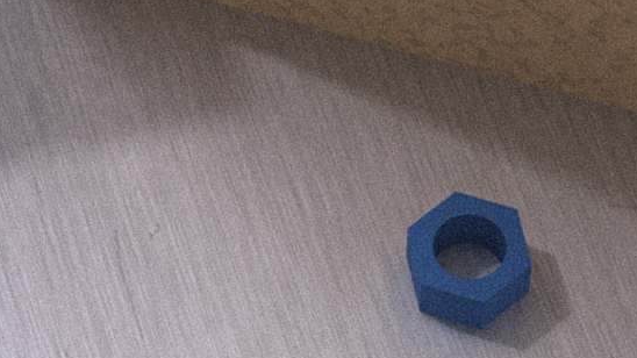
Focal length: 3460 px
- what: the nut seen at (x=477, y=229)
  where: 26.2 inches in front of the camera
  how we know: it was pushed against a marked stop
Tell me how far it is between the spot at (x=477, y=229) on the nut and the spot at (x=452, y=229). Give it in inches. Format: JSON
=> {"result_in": 0.2}
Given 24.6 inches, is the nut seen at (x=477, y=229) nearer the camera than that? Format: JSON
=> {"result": false}
